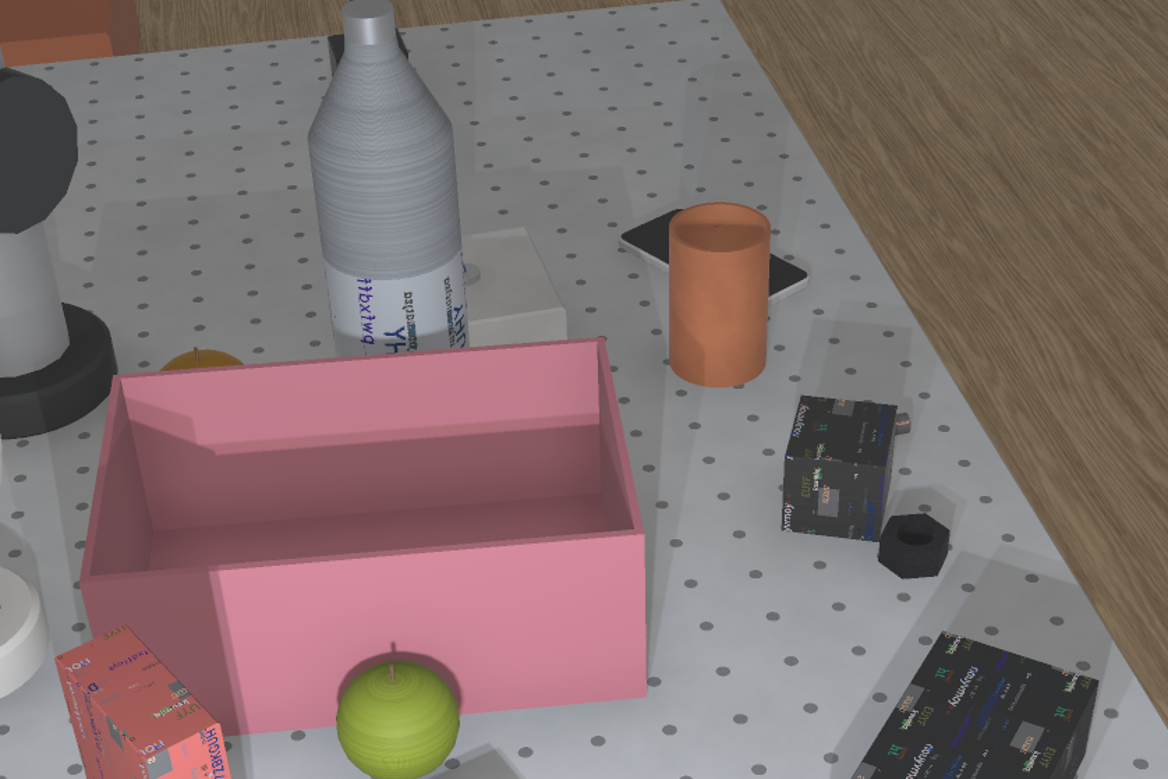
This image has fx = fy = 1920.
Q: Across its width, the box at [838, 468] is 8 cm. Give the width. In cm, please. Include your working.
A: Actual size ≈ 8.0 cm (from the question)
Answer: 8.0 cm
